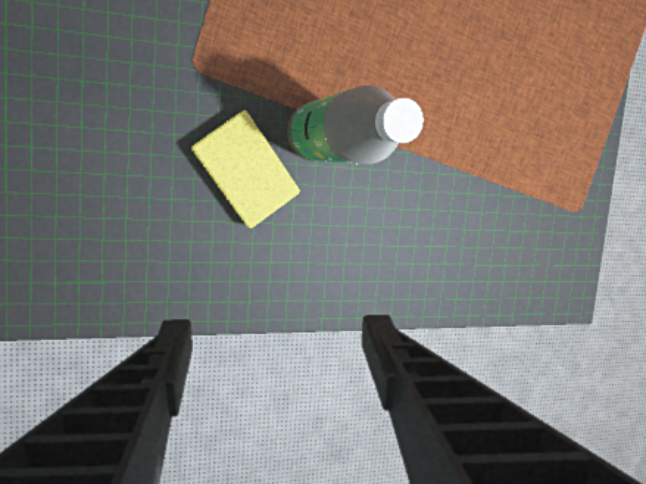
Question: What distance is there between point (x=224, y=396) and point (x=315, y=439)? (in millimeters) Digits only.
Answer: 336

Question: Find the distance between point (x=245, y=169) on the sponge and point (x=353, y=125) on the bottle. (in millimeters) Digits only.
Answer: 144

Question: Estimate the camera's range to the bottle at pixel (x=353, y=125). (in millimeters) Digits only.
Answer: 354

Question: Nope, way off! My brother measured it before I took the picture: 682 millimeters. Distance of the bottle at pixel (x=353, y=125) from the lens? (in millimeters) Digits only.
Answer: 682

